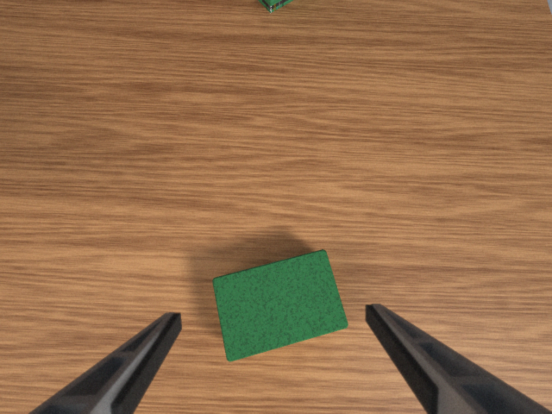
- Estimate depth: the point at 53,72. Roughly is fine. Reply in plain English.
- It's about 0.27 m away.
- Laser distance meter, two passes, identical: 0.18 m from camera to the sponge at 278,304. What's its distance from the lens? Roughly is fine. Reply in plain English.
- Based on your figure, 0.18 m.
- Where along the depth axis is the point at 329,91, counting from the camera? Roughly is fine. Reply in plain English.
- That's 0.26 m.
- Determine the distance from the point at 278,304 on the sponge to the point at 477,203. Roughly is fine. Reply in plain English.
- It comes to 0.21 m.
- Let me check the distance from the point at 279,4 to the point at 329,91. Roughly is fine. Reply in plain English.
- I get 0.13 m.
